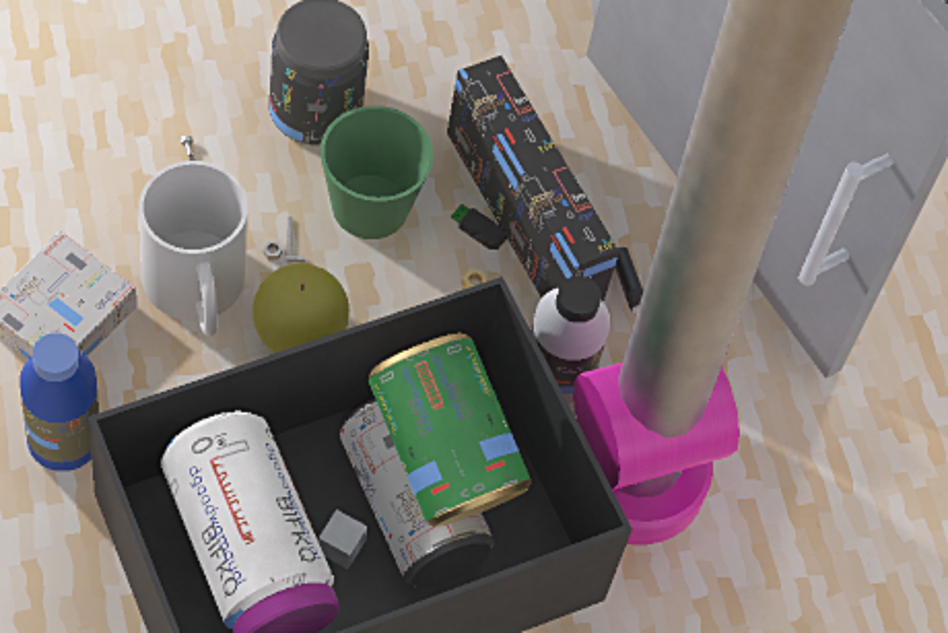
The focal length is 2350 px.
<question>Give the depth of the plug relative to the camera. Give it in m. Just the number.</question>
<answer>1.76</answer>
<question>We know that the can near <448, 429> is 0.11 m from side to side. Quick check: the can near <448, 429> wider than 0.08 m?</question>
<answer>yes</answer>
